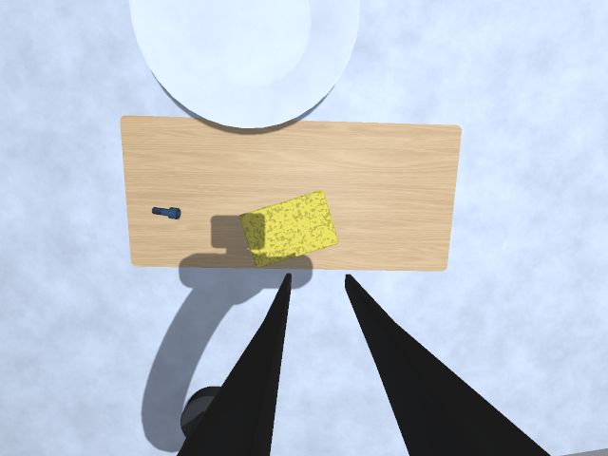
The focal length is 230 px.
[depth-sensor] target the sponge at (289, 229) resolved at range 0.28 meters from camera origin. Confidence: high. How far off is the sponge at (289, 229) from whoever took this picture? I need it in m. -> 0.28 meters
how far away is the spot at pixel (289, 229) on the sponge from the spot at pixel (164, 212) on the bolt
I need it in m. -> 0.166 meters
